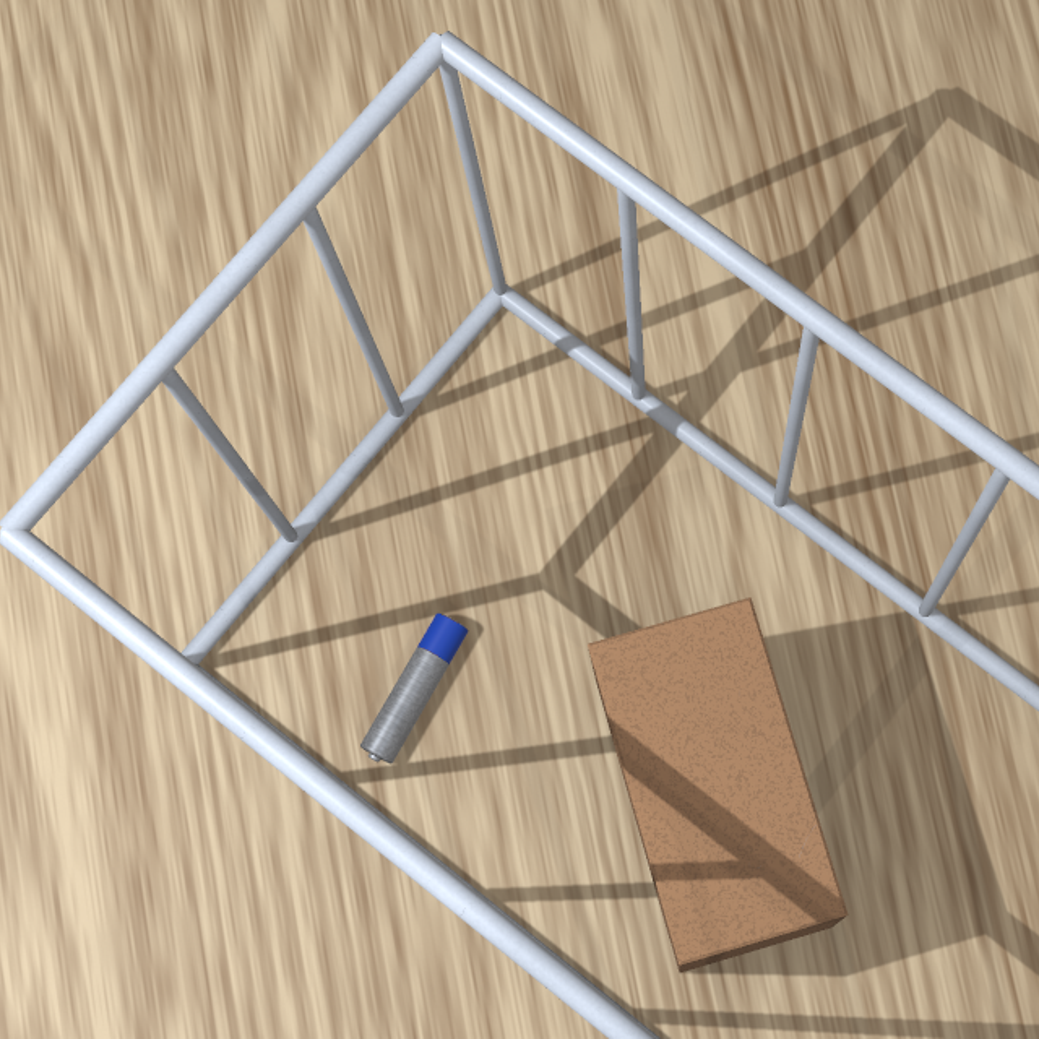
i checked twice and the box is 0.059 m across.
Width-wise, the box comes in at 0.059 m.
